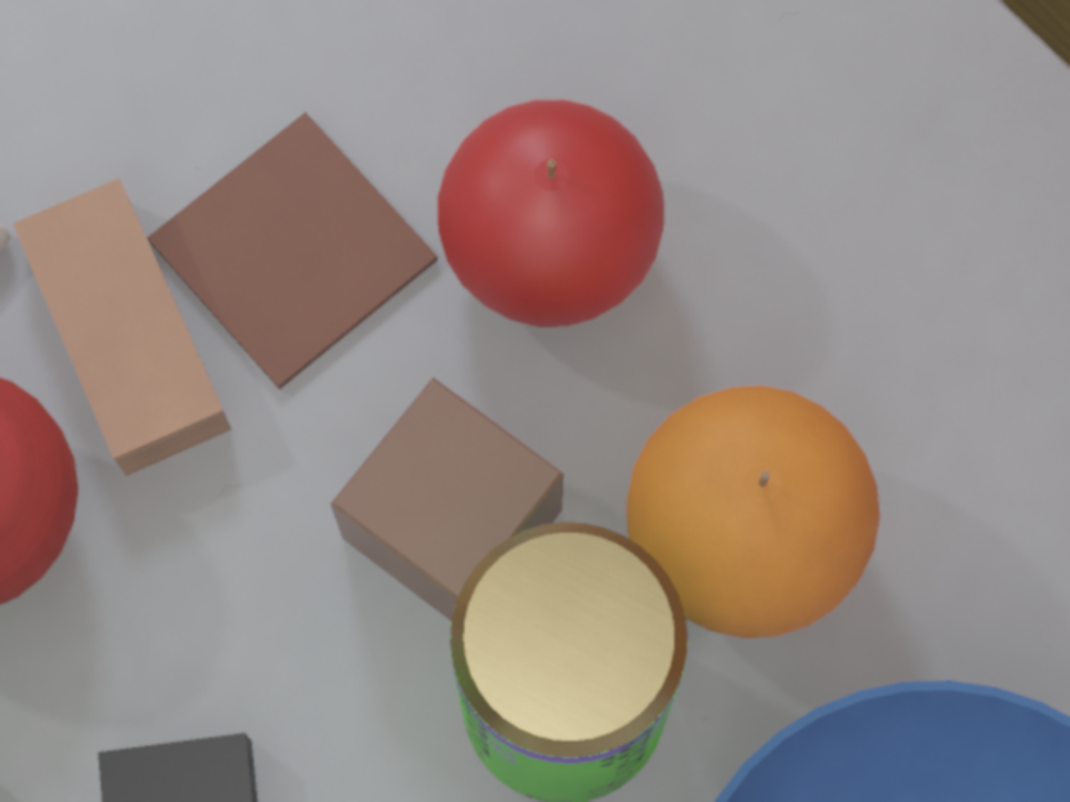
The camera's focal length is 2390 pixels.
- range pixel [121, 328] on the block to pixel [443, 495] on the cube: 12.8 cm
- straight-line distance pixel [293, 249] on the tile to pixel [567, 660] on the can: 21.9 cm
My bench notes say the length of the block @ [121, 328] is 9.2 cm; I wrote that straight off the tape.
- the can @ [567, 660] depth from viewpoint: 65.8 cm
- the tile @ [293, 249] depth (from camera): 81.5 cm
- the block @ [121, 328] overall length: 9.2 cm
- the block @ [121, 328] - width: 3.8 cm
